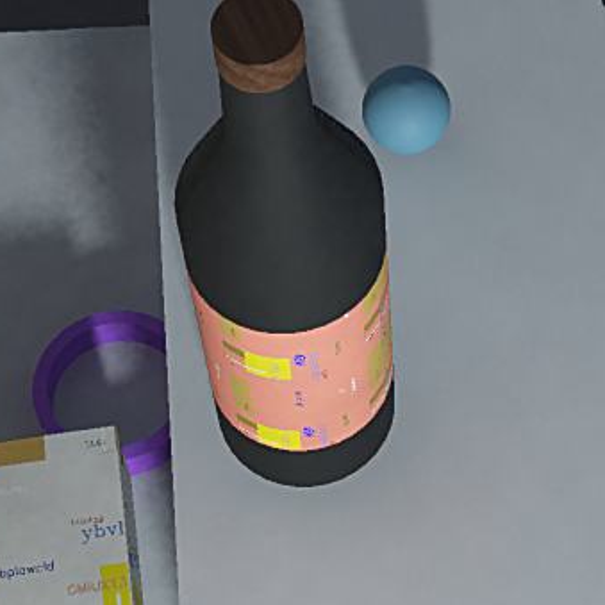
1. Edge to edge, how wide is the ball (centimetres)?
About 3.8 cm across.
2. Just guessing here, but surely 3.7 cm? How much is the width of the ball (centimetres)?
Roughly 3.8 cm.
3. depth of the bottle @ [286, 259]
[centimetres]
Somewhere near 87.2 cm.
